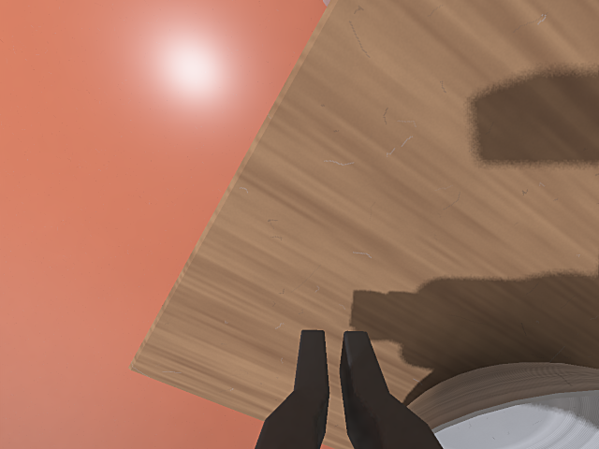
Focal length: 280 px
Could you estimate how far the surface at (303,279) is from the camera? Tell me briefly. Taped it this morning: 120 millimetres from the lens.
The z-distance from the camera to the surface at (303,279) is 120 millimetres.
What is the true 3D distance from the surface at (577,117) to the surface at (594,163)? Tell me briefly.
From the surface at (577,117) to the surface at (594,163) it is 19 millimetres.
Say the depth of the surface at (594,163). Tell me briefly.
The surface at (594,163) has a depth from the camera of 97 millimetres.
